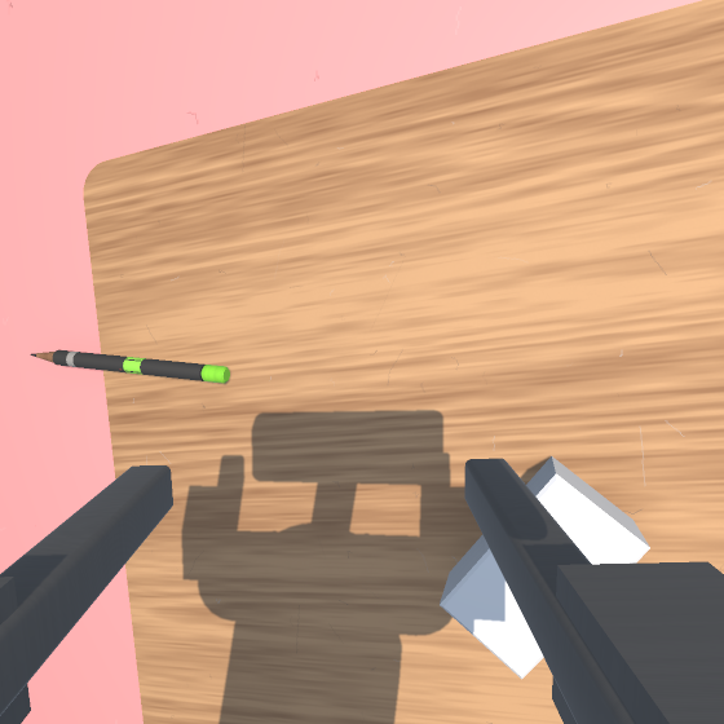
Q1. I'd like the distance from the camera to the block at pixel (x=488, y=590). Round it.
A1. Approx. 17 cm.

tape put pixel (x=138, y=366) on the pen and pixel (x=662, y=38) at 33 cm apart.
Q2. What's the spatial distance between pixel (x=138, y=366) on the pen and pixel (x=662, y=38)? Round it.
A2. 33 cm.

